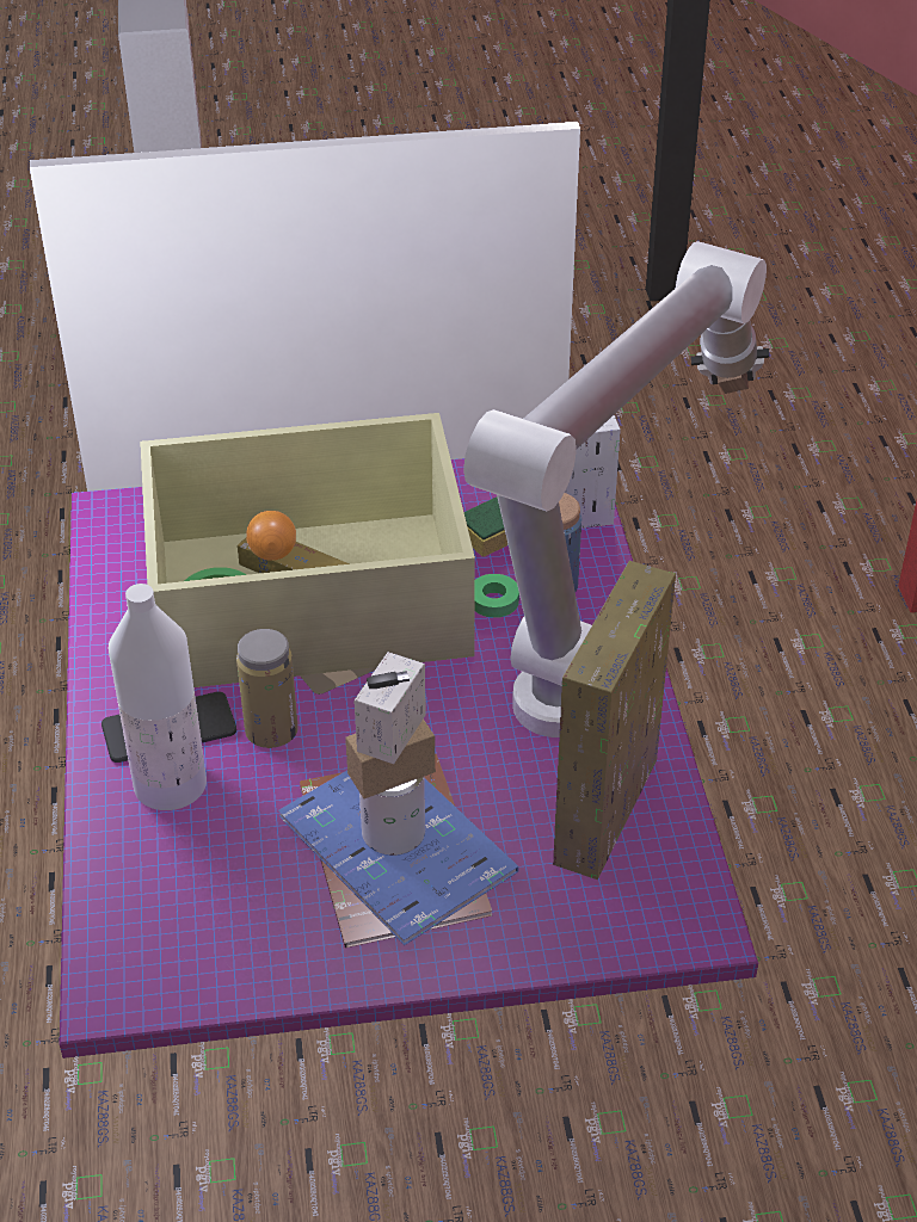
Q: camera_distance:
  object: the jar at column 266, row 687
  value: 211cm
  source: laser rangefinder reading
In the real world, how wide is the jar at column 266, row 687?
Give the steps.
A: Distance ≈ 211.0 cm (given)
Edge pixels: (240, 690), (294, 686)
Apparent span = √((294 - 240)² + (690 - 686)²) = 54 px
Focal length ≈ 1870 px
Real span = distance × apparent span / focal length = 211.0 × 54 / 1870 = 6.1 cm
